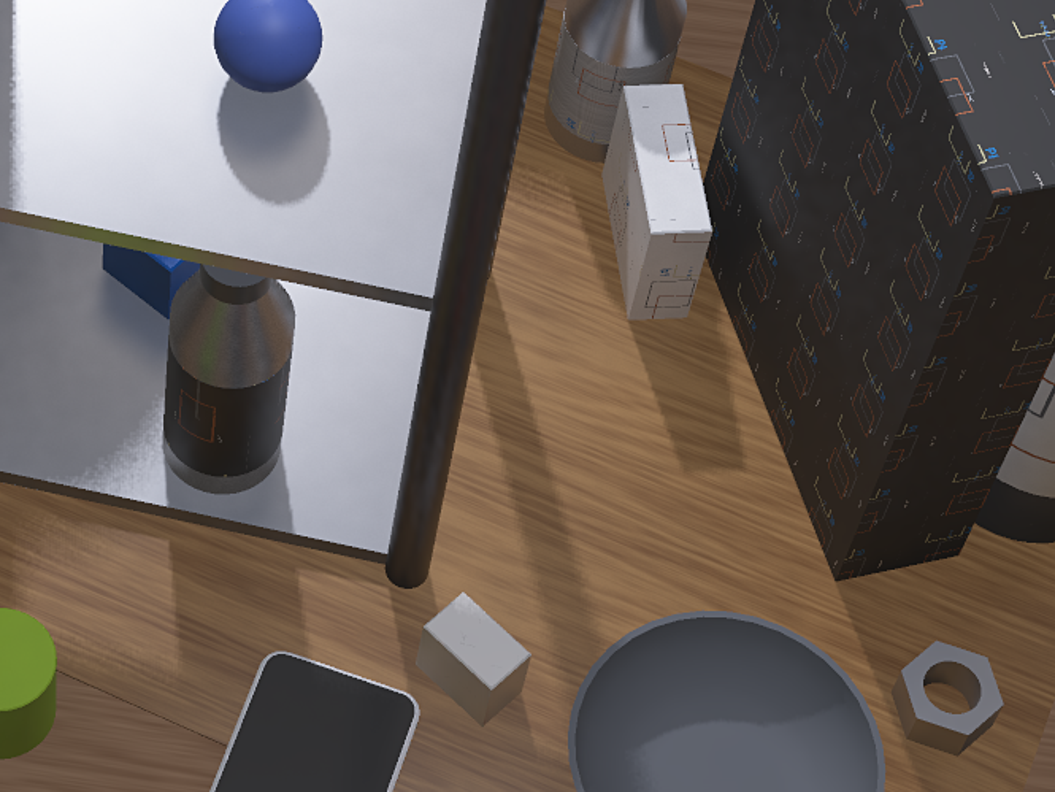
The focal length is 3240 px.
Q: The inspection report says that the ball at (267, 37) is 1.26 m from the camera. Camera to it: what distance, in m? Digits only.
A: 1.26
